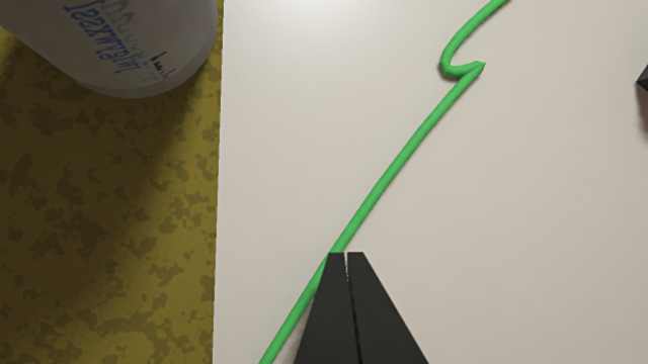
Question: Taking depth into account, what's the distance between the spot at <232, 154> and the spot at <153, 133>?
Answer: Around 1.1 in.

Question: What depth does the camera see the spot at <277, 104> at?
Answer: Around 7.4 in.

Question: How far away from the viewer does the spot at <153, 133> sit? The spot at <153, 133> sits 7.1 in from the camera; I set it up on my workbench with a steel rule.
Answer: 7.1 in.

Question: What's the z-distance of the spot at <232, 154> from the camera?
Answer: Around 7.2 in.

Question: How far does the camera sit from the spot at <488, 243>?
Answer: Around 7.7 in.

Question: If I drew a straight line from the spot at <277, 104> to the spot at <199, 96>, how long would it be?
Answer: Around 1.1 in.

